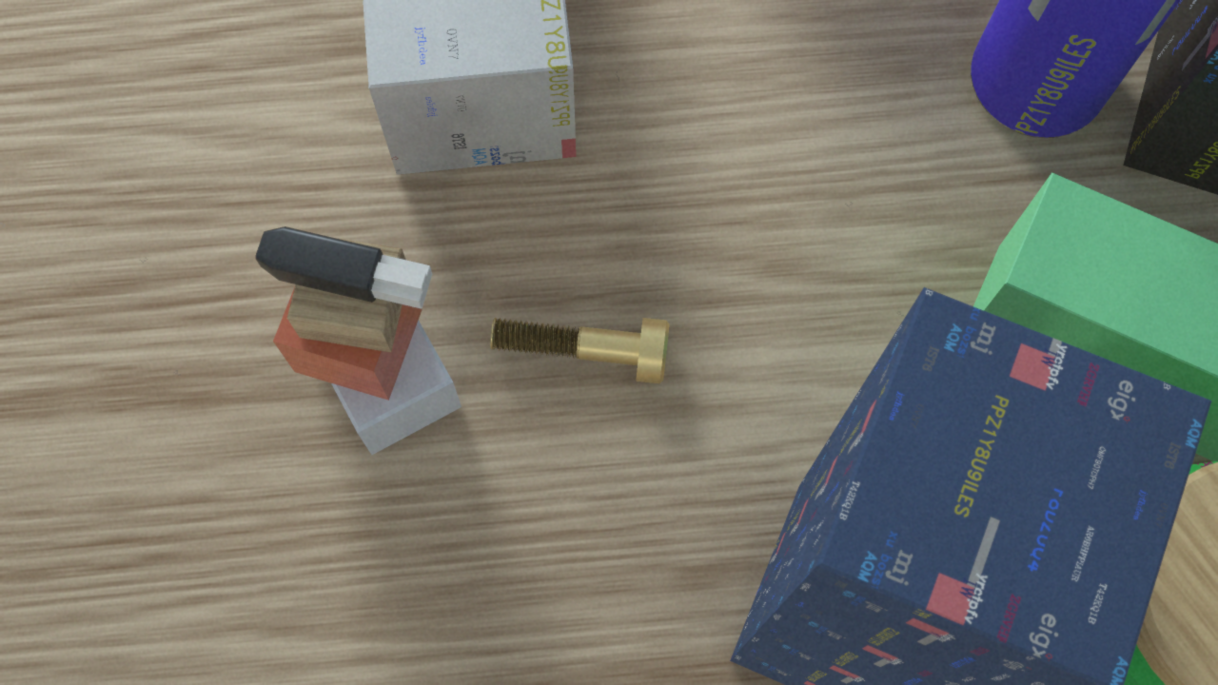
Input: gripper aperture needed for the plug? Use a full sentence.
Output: Edge to edge, the plug spans 1.5cm.
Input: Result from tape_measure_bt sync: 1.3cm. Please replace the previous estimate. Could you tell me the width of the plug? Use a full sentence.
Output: In reality, the plug is 1.3cm wide.
